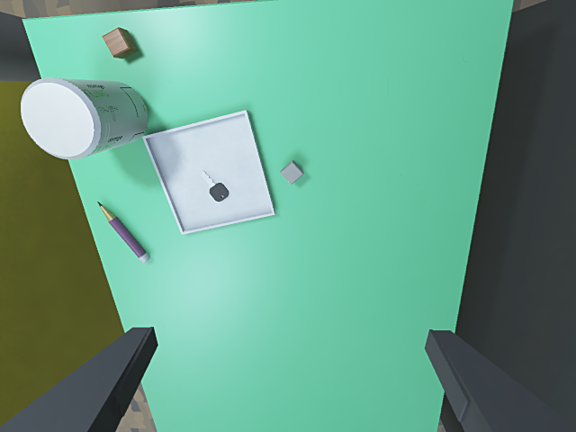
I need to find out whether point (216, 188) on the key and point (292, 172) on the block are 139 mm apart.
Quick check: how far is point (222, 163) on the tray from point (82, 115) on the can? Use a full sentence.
The distance from point (222, 163) on the tray to point (82, 115) on the can is 162 mm.
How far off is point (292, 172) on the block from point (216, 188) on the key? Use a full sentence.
Measured point to point, point (216, 188) on the key and point (292, 172) on the block are 106 mm apart.
